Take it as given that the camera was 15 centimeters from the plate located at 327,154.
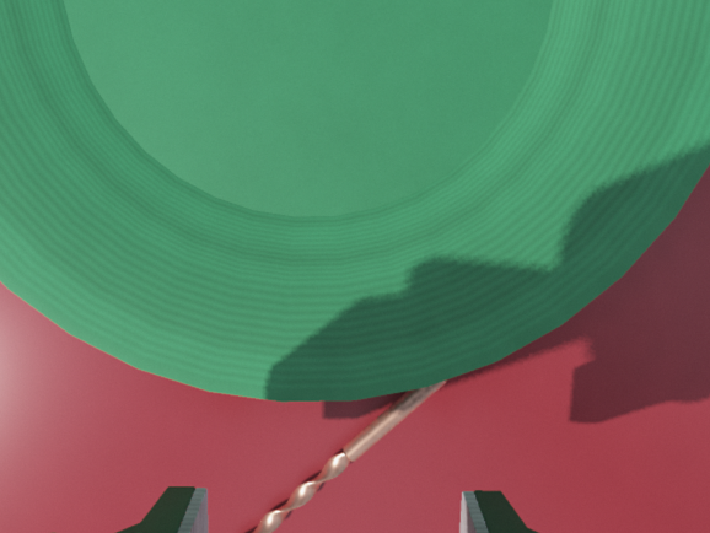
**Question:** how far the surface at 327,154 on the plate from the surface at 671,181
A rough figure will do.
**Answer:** 8 centimeters

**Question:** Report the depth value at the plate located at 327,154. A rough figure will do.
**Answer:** According to the information above, 15 centimeters.

